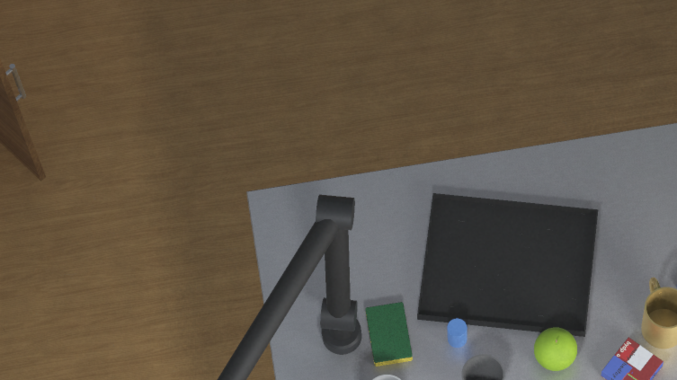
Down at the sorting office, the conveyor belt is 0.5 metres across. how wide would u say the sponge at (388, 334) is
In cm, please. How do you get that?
Distance ≈ 441.6 cm
Edges: (369, 337), (407, 331)
Span in the image = sqrt((407 - 369)^2 + (337 - 331)^2) = 38 px
Focal length ≈ 2500 px
Physical span = distance * span in the image / focal length = 441.6 * 38 / 2500 = 6.7 cm
